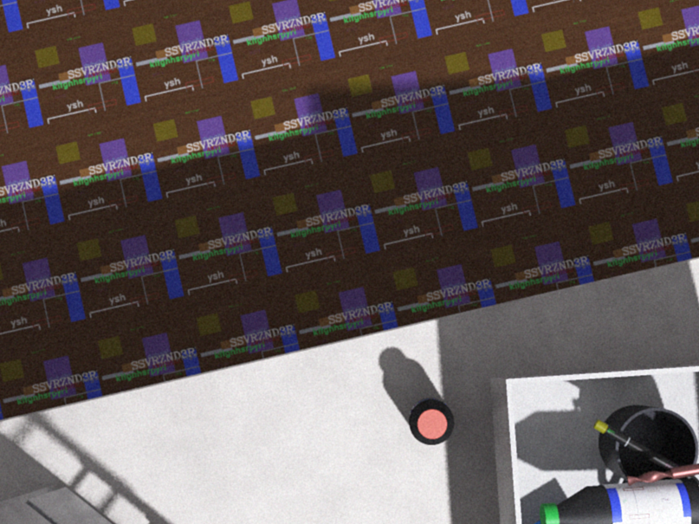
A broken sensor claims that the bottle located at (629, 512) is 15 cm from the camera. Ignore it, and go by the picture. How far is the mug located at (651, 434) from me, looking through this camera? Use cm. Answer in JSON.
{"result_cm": 126.8}
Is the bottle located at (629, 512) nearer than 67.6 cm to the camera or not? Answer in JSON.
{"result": false}
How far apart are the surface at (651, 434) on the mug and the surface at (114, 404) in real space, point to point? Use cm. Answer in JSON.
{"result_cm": 61.8}
